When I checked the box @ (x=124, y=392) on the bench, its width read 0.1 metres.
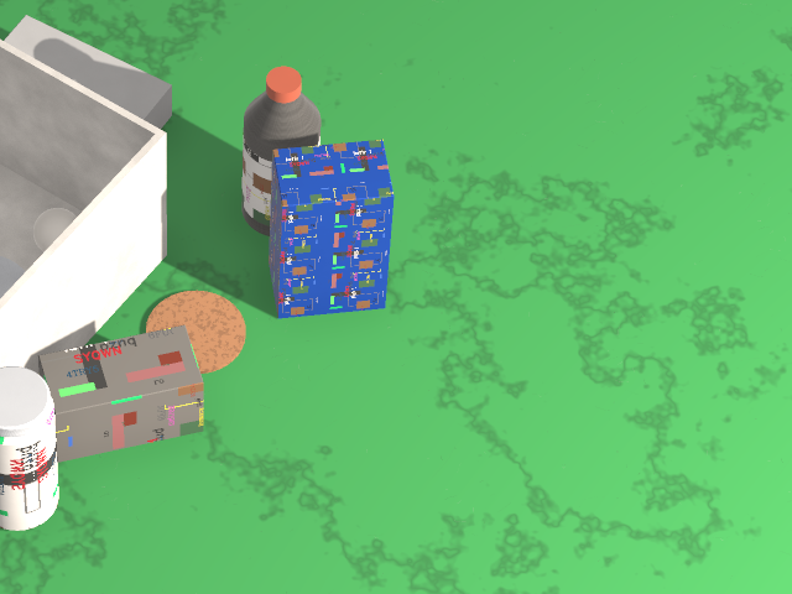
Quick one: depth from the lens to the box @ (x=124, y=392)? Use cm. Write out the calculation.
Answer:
Actual size: about 10.0 cm, as given
Opposite edges: (54, 407), (201, 376)
Size in the image = sqrt((201 - 54)^2 + (407 - 376)^2) = 150 px
Focal length: about 3460 px
Distance from the camera = focal length * actual size / size in the image = 3460 * 10.0 / 150 = 230.7 cm
